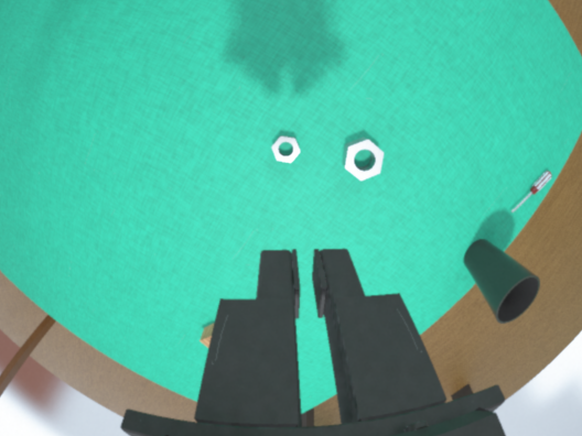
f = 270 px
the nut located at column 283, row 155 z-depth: 27.7 cm
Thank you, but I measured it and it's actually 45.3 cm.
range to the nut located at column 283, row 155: 45.3 cm
